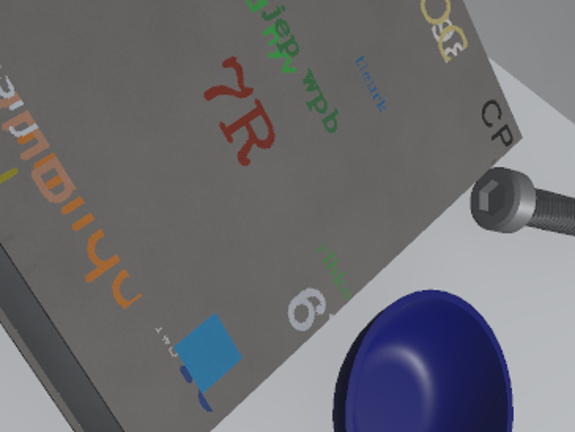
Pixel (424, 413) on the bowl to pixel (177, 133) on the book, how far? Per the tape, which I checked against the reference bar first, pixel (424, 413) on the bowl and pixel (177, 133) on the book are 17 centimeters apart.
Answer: 17 centimeters.
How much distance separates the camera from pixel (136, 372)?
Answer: ~26.6 centimeters.
